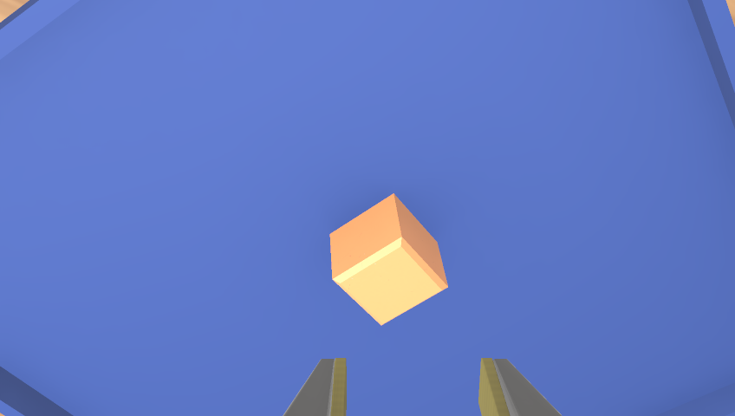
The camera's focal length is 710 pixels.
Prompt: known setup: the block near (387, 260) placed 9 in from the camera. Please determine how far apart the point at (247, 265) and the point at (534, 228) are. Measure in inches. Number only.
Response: 4

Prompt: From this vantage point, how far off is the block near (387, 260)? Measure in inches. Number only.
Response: 9

